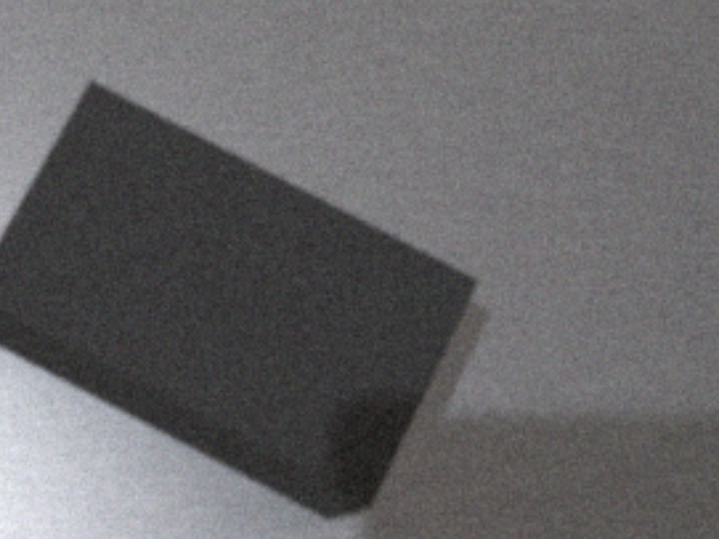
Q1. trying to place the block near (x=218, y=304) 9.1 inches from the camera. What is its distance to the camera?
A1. 7.6 inches

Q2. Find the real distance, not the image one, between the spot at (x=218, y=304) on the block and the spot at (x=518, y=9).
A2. 3.7 inches

